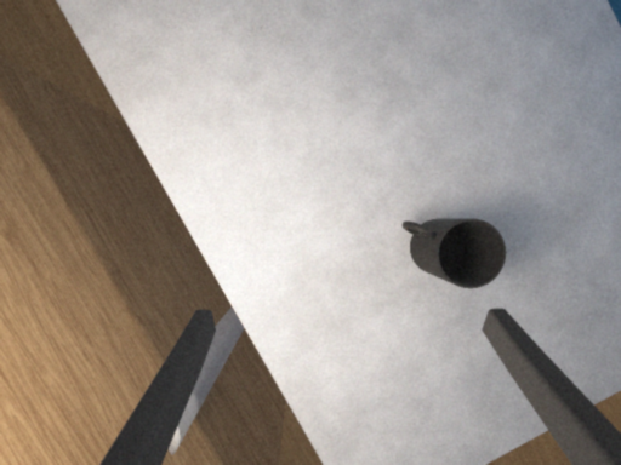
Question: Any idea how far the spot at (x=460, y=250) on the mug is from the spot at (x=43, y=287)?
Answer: About 60.6 cm

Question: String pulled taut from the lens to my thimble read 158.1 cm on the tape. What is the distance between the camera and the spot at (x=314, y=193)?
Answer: About 49 cm

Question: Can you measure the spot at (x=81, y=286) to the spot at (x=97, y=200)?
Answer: About 23.4 cm

